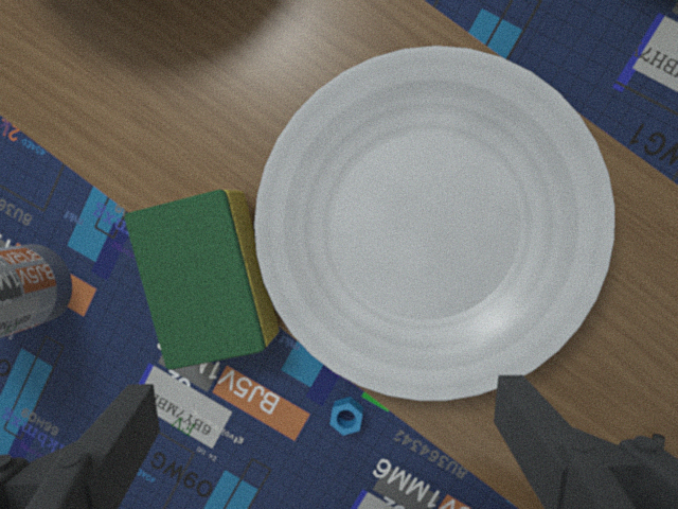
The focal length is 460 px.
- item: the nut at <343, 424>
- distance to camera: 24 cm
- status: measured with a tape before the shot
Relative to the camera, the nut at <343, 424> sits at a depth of 24 cm.
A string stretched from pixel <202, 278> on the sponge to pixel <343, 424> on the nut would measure 10.6 cm.
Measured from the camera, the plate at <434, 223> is 22.4 cm away.
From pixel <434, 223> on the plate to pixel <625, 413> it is 13.3 cm.
